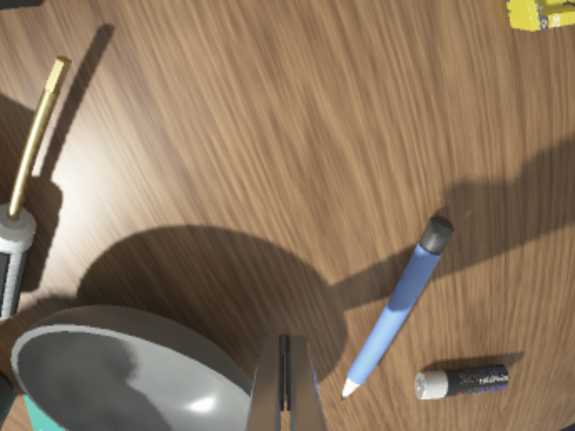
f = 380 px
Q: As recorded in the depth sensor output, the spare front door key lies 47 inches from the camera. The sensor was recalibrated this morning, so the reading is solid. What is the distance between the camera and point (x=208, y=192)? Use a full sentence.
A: The distance from the camera to point (x=208, y=192) is 4.7 inches.
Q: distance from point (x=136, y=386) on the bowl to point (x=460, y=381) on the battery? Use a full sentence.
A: Point (x=136, y=386) on the bowl and point (x=460, y=381) on the battery are 6.4 inches apart.
